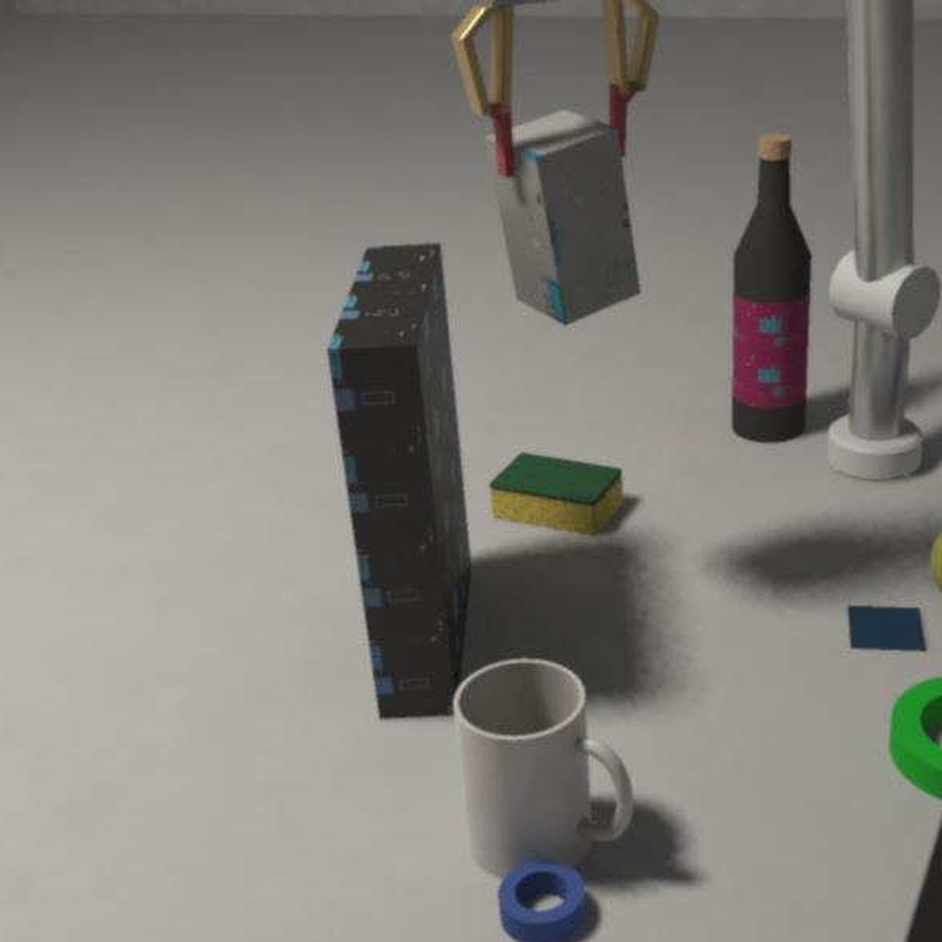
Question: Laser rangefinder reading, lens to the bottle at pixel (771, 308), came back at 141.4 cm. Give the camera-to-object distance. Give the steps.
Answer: Depth = 141.4 cm (given)
No estimate is needed, so the answer is 141.4 cm.
